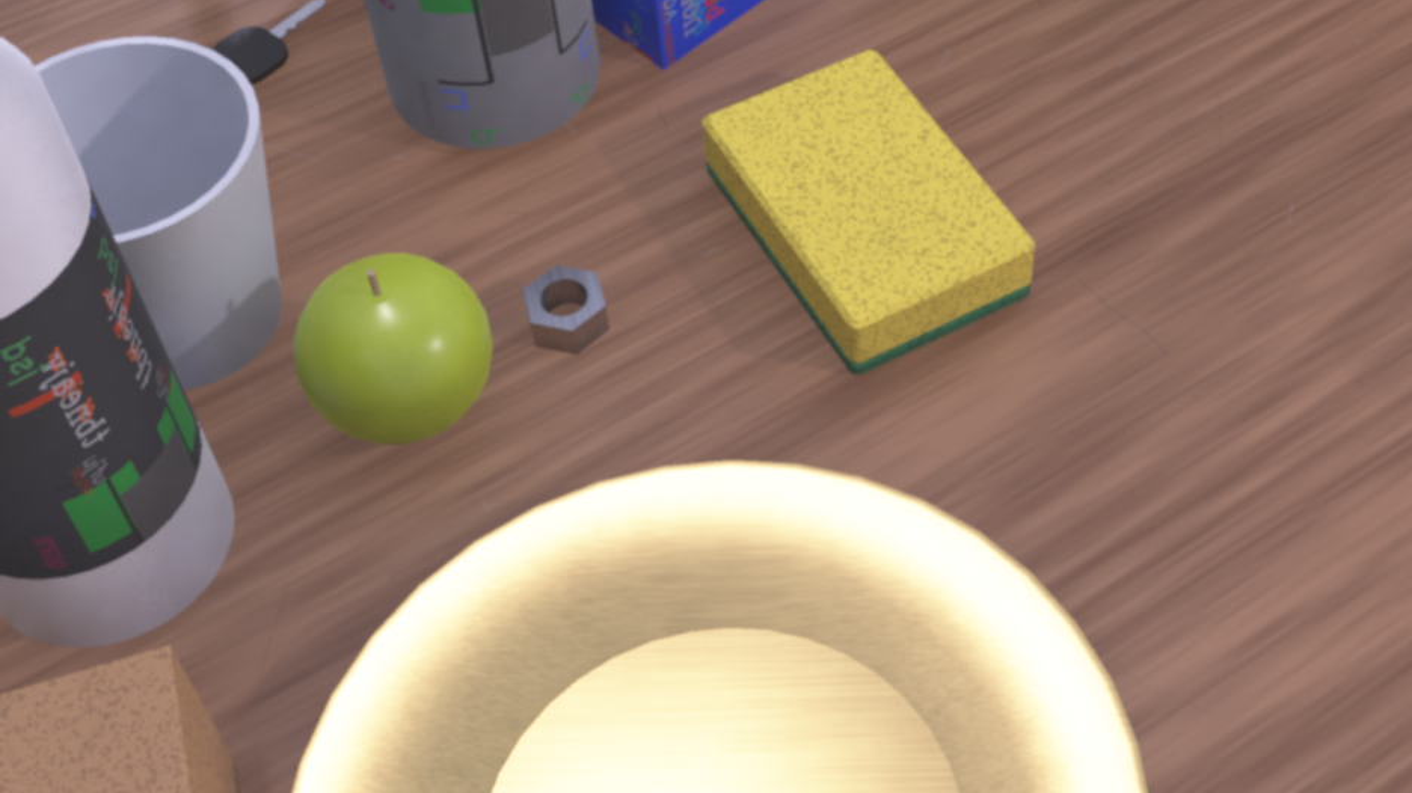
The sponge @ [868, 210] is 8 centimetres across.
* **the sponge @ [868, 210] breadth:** 8 centimetres
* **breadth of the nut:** 3 centimetres
